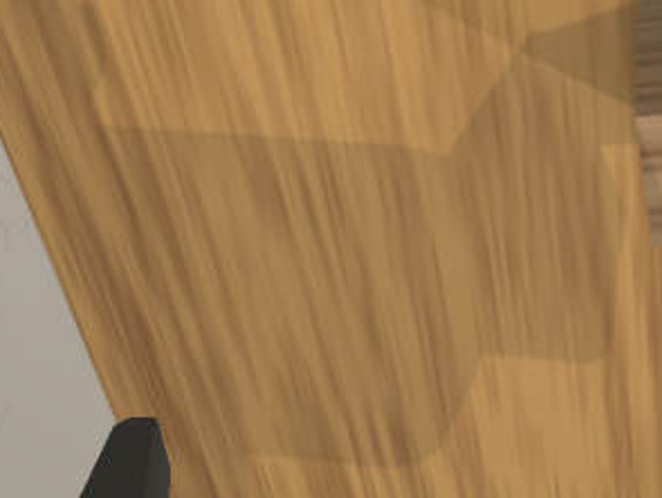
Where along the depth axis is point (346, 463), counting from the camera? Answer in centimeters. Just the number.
33

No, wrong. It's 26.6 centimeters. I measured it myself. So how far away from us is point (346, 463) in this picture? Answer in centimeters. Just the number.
26.6

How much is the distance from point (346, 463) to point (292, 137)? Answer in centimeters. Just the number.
9

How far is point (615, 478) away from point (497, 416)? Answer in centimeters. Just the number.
3

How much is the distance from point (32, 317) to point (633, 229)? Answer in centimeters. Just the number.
13.7

